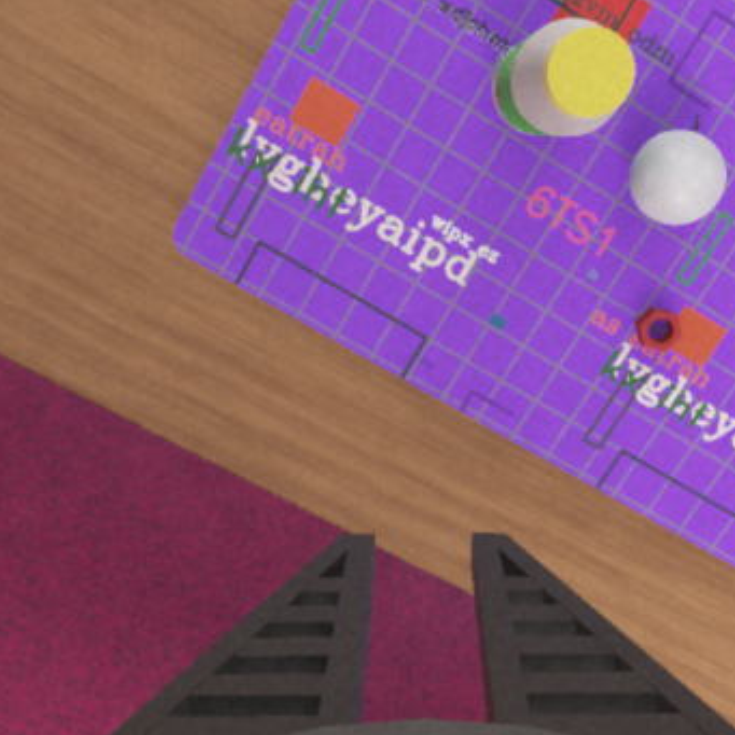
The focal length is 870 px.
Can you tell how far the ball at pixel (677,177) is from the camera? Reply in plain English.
In camera coordinates, the ball at pixel (677,177) has a depth of 14.6 inches.
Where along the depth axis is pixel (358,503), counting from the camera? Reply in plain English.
The range from the camera to pixel (358,503) is 18.3 inches.
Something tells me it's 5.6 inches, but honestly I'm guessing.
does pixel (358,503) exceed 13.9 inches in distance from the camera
Yes
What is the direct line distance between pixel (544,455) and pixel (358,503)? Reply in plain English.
Taking depth into account, pixel (544,455) and pixel (358,503) are 4 inches apart.
